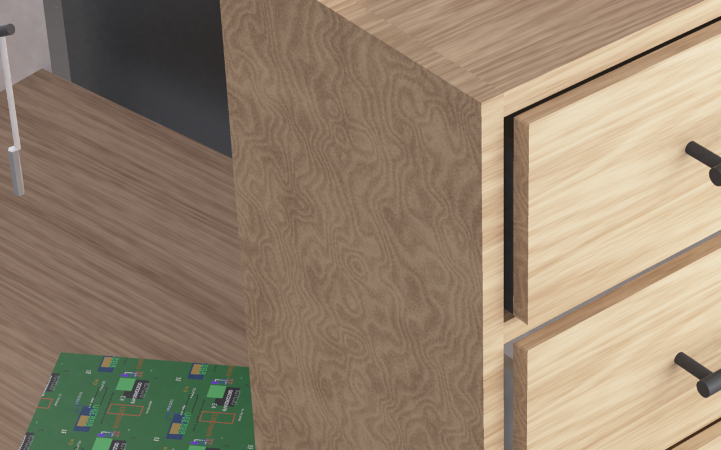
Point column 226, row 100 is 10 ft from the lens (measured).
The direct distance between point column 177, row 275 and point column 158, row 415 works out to 0.9 ft.
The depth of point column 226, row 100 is 10 ft.
